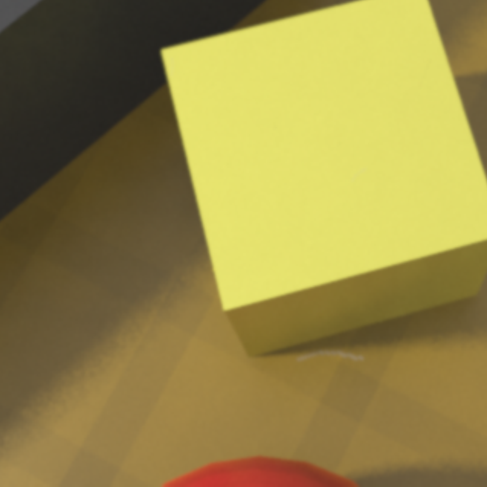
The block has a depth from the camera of 24 centimeters.
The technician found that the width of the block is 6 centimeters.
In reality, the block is 6 centimeters wide.
